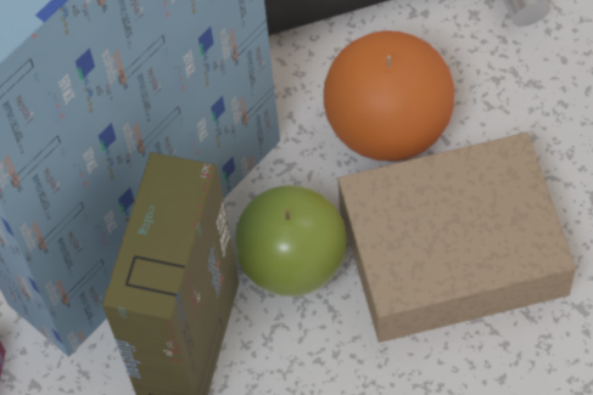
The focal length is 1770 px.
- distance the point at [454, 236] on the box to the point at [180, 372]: 18.9 cm.
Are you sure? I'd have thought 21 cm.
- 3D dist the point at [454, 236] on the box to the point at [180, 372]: 18.9 cm.
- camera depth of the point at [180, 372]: 98.7 cm.
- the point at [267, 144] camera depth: 112.5 cm.
